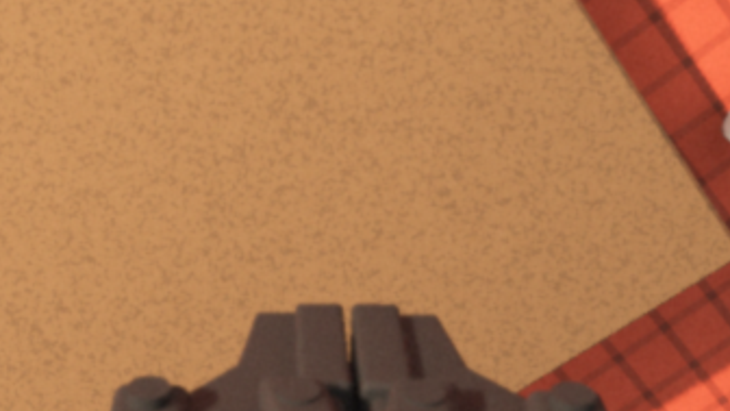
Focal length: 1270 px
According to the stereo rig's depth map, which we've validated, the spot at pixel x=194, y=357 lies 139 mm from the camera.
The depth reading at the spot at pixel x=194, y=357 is 139 mm.
